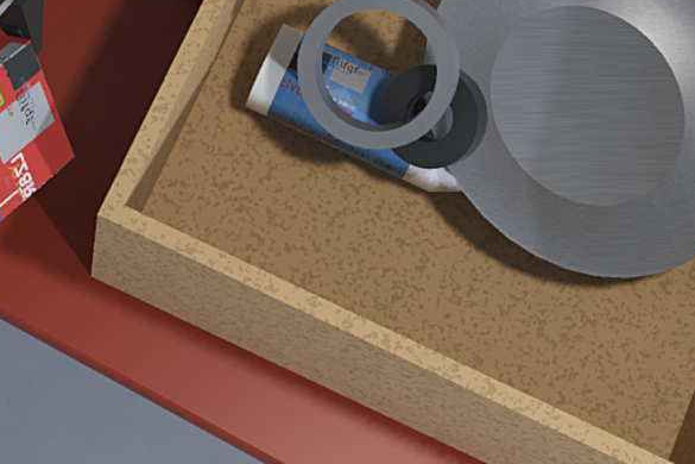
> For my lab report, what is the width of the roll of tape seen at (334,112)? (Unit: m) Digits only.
0.1
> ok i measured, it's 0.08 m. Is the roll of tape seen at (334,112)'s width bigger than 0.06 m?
Yes.
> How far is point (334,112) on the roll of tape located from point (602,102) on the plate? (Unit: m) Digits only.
0.16
